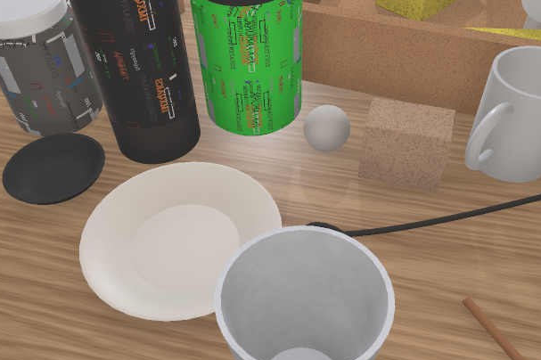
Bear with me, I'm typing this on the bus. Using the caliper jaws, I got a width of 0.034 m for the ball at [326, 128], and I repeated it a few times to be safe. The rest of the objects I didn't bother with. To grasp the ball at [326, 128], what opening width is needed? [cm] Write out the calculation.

Physical size ≈ 3.4 cm, as given
There's nothing to calculate: the width is 3.4 cm.
